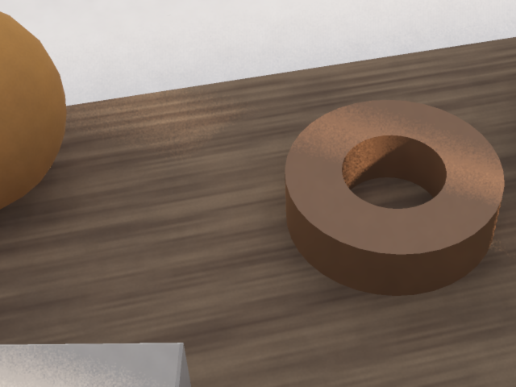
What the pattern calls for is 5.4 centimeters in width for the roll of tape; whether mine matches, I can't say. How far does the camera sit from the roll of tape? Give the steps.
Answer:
True size ≈ 6.4 cm
Edge pixels: (285, 197), (501, 197)
Size in the image = 501 - 285 = 216 px
Focal length ≈ 890 px
Distance = focal length · true size / size in the image = 890 · 6.4 / 216 = 26.4 cm
